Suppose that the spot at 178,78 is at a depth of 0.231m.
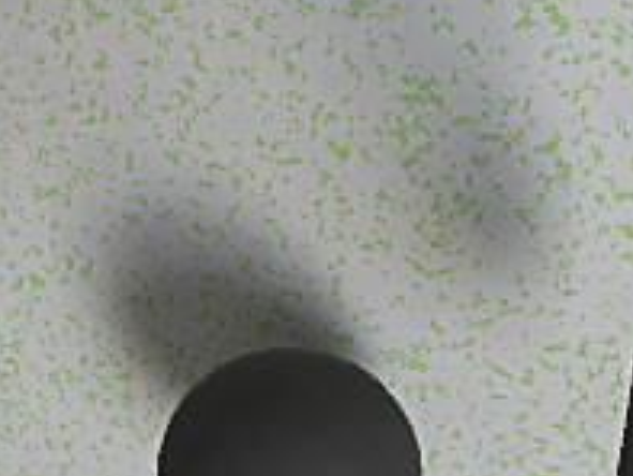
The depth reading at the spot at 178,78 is 0.231m.
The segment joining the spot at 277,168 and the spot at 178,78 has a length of 0.036m.
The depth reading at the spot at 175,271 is 0.251m.
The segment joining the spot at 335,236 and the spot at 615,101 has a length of 0.079m.
